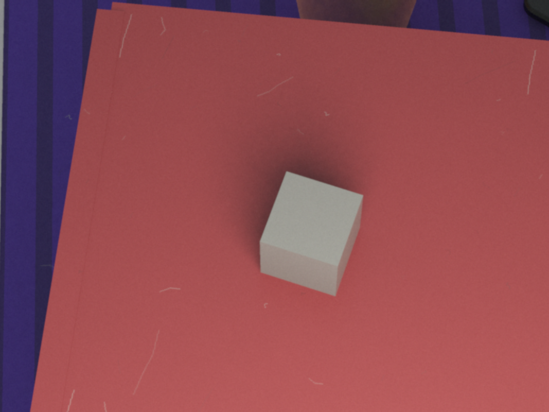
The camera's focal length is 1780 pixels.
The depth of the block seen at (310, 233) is 545 mm.
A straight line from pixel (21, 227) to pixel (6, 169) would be 37 mm long.
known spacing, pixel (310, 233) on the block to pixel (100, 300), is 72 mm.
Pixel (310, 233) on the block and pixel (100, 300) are 72 mm apart.
